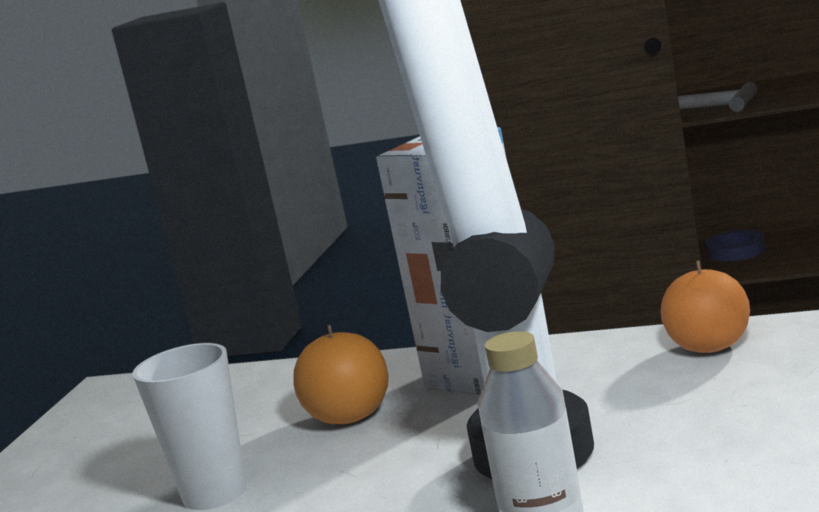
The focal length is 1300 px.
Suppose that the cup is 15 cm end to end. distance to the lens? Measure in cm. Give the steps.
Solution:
Physical size: about 15.0 cm (as stated)
Endpoints: (173, 348), (233, 500)
Apparent size = sqrt((233 - 173)^2 + (500 - 348)^2) = 163 px
Depth = focal length * physical size / apparent size = 1300 * 15.0 / 163 = 119.6 cm
